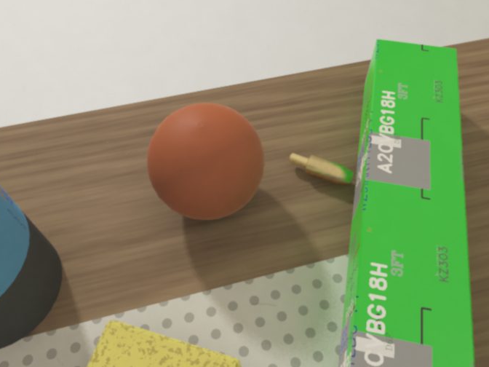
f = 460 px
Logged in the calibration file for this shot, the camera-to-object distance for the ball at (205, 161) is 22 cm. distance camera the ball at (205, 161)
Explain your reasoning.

Depth = 22.0 cm, as given
There's nothing to calculate: the depth is 22.0 cm.
